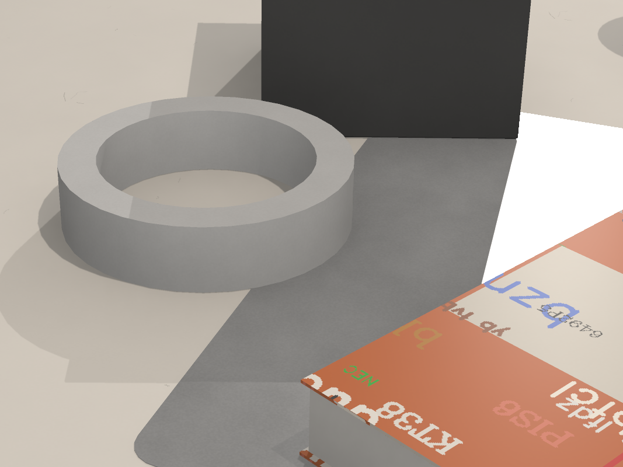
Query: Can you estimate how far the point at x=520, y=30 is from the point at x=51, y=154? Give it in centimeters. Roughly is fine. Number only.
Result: 18
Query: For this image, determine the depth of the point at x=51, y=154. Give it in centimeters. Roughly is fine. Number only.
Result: 56
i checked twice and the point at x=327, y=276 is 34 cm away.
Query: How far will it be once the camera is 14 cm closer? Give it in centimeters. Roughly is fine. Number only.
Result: 20
